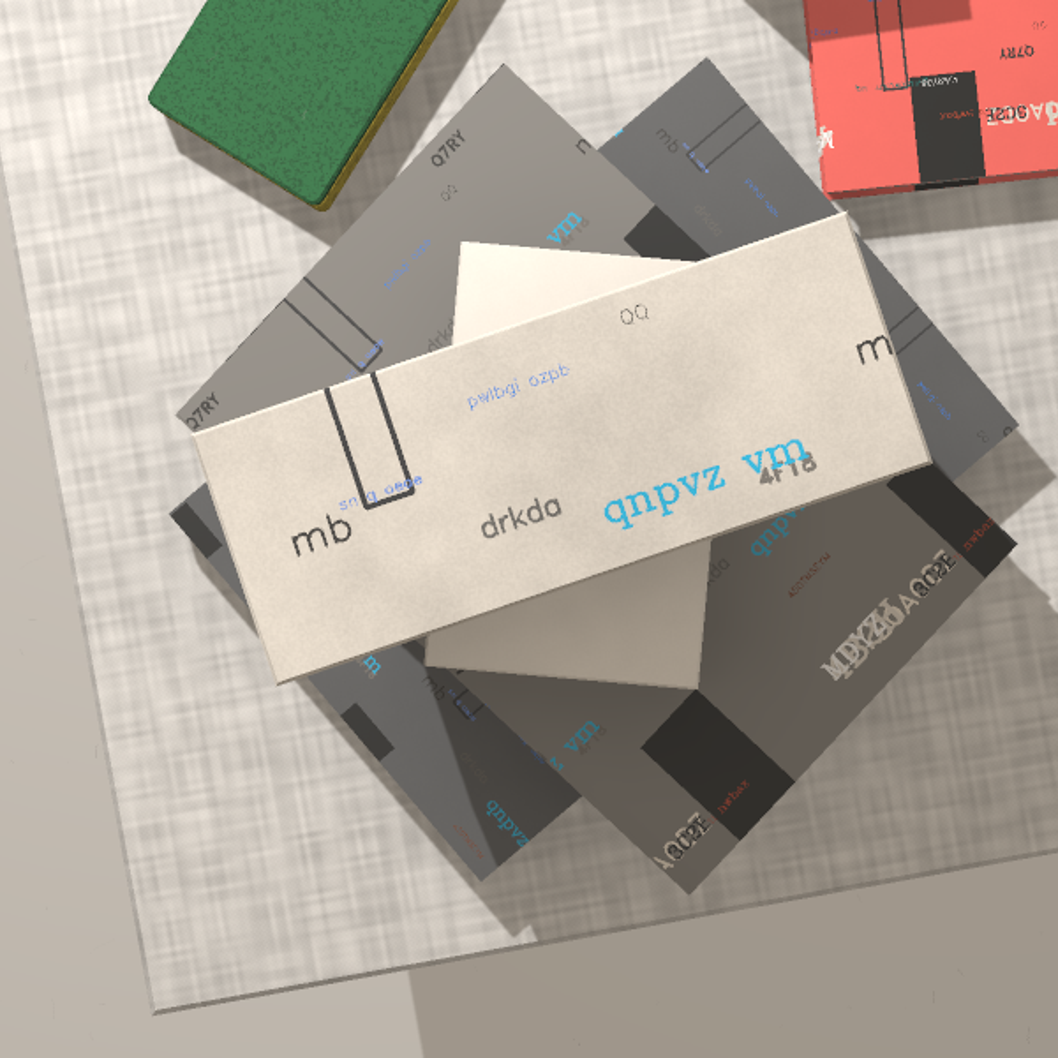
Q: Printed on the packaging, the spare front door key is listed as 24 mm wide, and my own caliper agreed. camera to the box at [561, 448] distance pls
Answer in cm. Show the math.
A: Actual size ≈ 5.9 cm
Edge pixels: (519, 324), (604, 574)
Apparent size = √((604 - 519)² + (574 - 324)²) = 264 px
Focal length ≈ 2970 px
Depth = focal length · actual size / apparent size = 2970 · 5.9 / 264 = 66.4 cm
